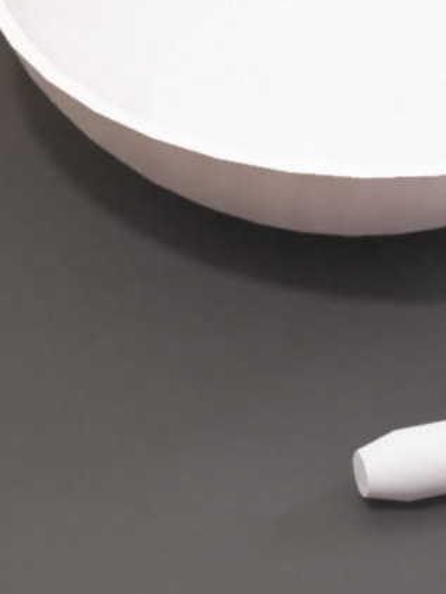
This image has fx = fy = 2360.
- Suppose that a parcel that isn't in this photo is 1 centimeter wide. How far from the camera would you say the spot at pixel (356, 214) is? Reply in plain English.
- The depth of the spot at pixel (356, 214) is 40 centimeters.
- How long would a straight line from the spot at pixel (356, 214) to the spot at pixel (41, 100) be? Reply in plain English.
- A string stretched from the spot at pixel (356, 214) to the spot at pixel (41, 100) would measure 9 centimeters.
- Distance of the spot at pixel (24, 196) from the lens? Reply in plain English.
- Relative to the camera, the spot at pixel (24, 196) sits at a depth of 44 centimeters.
